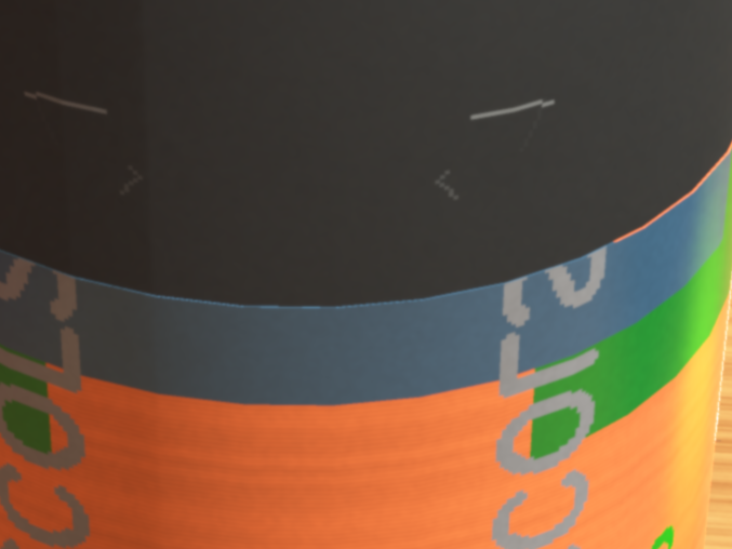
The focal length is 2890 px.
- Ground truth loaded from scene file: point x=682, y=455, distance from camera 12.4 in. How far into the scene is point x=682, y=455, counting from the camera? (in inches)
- 12.4 in
